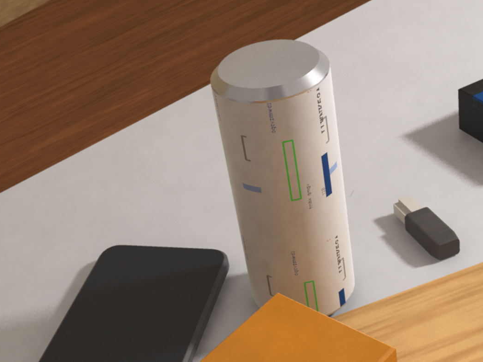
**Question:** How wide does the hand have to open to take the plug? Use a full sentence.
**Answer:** The plug has a width of 0.7 inches.

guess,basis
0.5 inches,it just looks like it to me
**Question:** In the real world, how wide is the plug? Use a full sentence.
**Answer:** The width across the plug works out to 0.7 inches.

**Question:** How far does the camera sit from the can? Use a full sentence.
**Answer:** The can has a depth from the camera of 15.5 inches.

